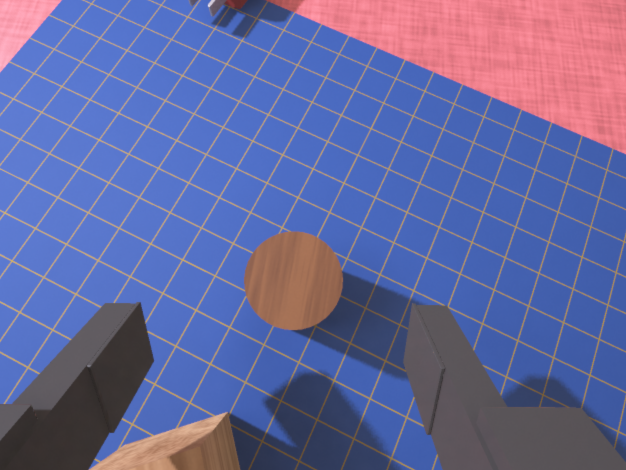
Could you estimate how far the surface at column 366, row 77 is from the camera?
The camera is 0.185 m from the surface at column 366, row 77.
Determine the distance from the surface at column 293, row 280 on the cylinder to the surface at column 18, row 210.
Roughly 0.138 m.
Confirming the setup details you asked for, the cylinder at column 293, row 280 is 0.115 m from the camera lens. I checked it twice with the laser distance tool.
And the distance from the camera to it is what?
0.115 m from the camera.
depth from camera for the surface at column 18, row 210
That's 0.16 m.
